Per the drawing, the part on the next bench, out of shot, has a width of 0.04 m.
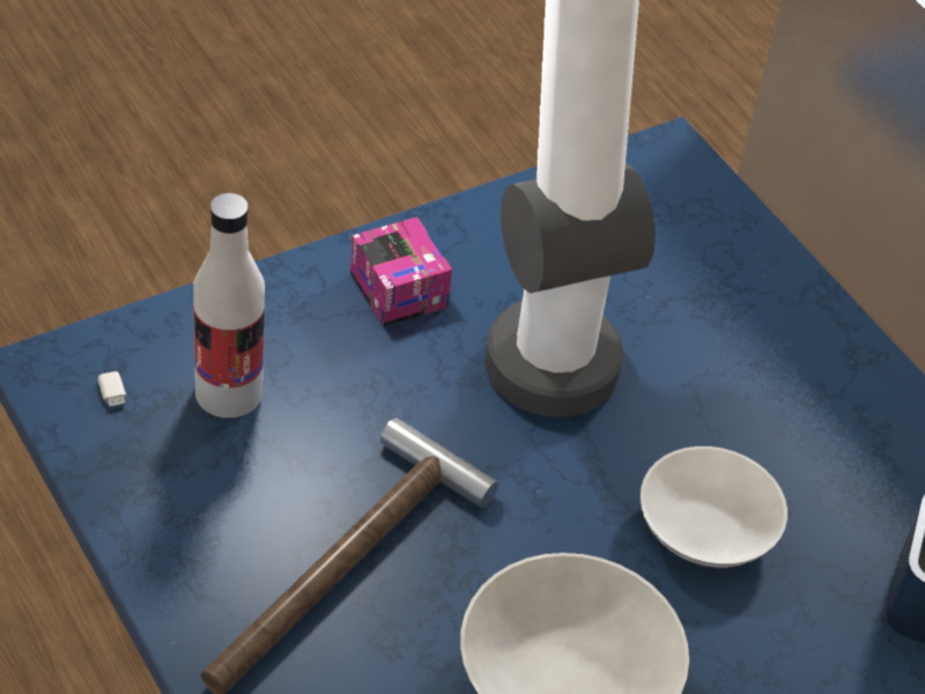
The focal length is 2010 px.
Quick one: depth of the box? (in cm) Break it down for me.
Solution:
True size ≈ 8.8 cm
Edges: (357, 284), (444, 258)
Size in the image = √((444 − 357)² + (284 − 258)²) = 91 px
Depth = focal length × true size / size in the image = 2010 × 8.8 / 91 = 194.4 cm
